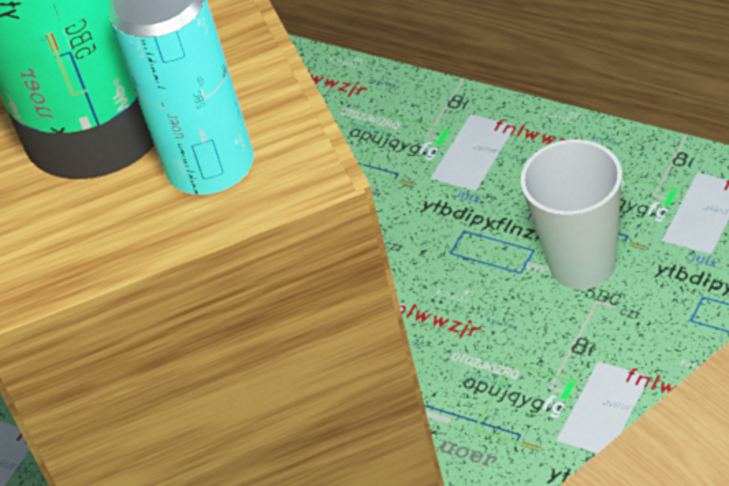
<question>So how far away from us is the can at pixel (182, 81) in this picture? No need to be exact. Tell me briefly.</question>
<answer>Along the camera's viewing axis, the can at pixel (182, 81) is 110 centimeters out.</answer>
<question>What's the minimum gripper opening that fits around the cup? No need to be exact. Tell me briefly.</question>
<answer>The cup measures 7 centimeters across.</answer>
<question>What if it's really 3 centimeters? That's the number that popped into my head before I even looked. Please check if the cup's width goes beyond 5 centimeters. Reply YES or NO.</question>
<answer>YES</answer>
